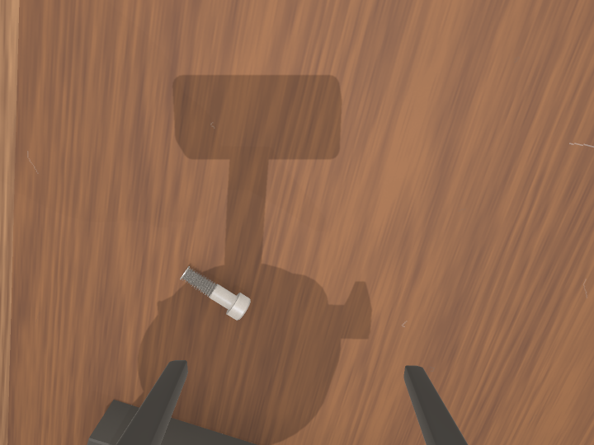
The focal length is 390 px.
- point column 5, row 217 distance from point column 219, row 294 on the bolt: 11.2 centimeters
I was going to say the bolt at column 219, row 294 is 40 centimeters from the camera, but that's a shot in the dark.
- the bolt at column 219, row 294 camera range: 18.9 centimeters
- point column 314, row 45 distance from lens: 16.6 centimeters
